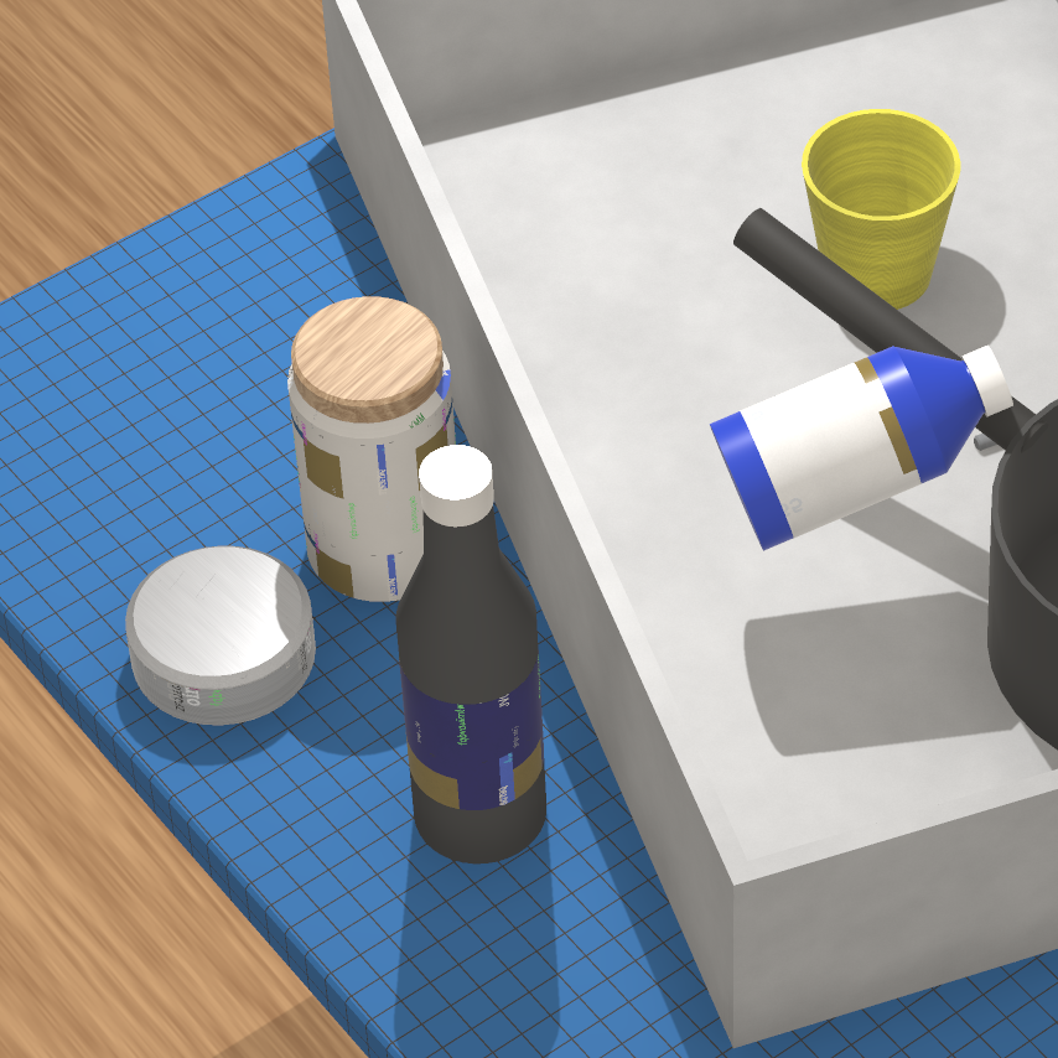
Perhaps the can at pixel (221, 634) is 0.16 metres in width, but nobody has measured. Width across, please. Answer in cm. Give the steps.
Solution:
Depth ≈ 194.8 cm
Edge pixels: (129, 646), (312, 623)
Apparent size = √((312 - 129)² + (646 - 623)²) = 184 px
Focal length ≈ 4270 px
Actual size = depth · apparent size / focal length = 194.8 · 184 / 4270 = 8.4 cm
